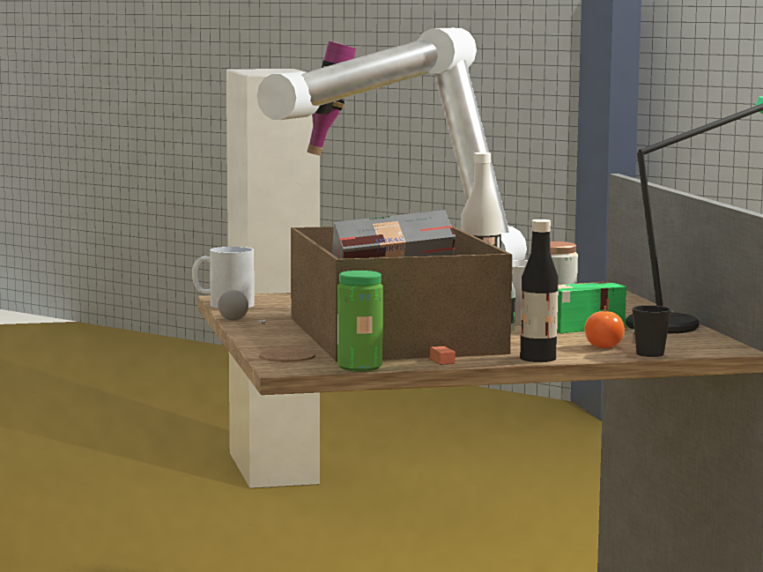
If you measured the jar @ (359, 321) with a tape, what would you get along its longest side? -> 0.16 metres.
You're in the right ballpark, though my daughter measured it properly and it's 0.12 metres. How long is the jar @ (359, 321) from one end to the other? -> 0.12 metres.
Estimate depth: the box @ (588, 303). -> 2.36 metres.
